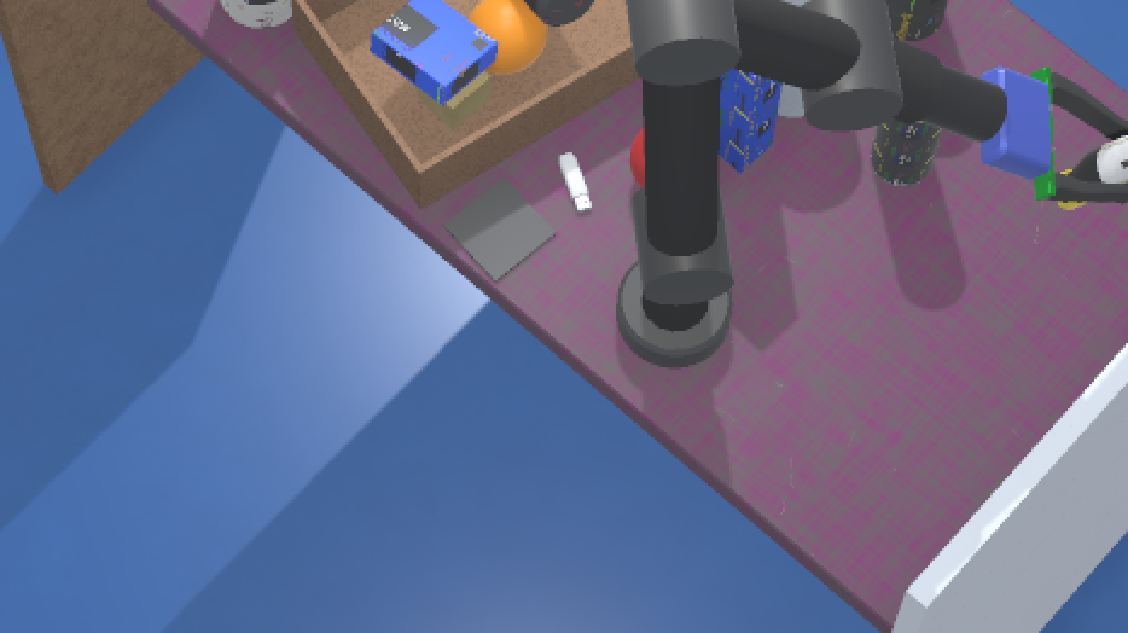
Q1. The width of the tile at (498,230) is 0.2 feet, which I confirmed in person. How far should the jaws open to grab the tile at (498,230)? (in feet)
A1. 0.2 feet

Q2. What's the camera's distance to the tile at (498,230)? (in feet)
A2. Depth: 9 feet.

